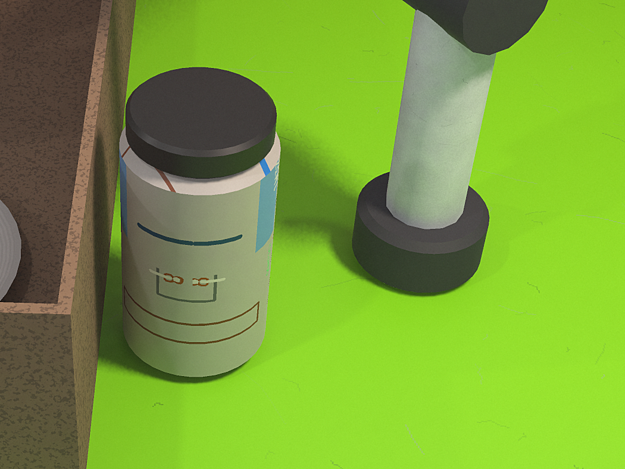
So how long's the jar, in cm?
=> 15 cm.
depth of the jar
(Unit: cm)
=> 54 cm.
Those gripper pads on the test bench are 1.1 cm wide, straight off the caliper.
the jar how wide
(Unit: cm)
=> 7 cm.
